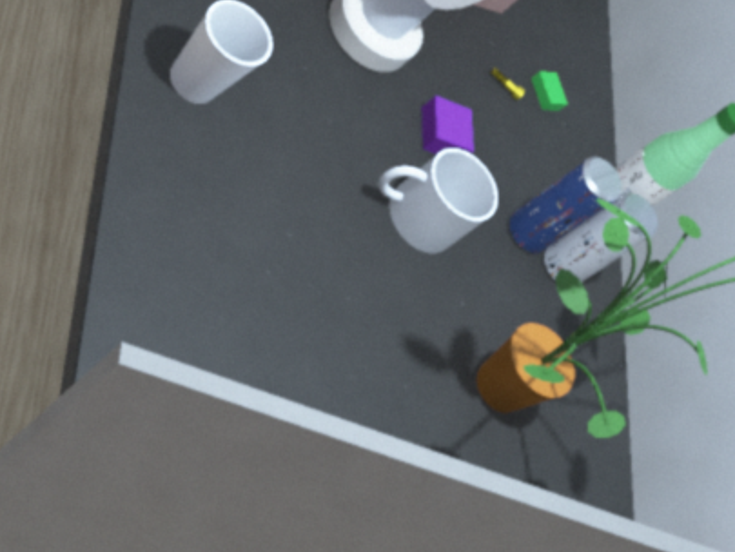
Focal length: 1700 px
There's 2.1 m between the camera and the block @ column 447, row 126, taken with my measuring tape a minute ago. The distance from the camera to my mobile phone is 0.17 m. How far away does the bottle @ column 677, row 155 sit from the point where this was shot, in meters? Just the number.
2.1
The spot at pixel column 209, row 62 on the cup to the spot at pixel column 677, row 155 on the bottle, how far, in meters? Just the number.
0.61
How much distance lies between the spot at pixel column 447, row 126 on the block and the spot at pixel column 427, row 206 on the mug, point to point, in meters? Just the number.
0.17
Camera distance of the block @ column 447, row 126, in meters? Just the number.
2.1
